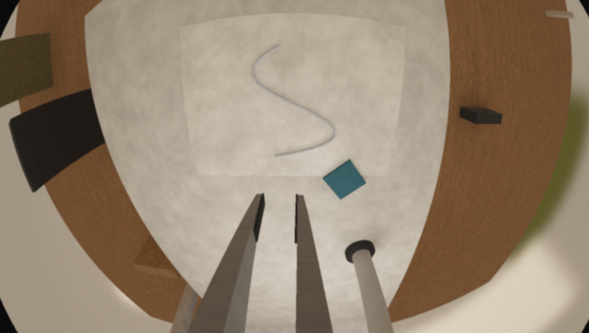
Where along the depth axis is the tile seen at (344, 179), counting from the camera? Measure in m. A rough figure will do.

0.42

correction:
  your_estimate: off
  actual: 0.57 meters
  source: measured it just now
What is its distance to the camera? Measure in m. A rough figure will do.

0.57

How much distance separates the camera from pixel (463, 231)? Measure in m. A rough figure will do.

2.4

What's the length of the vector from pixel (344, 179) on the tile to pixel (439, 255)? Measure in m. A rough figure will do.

3.46

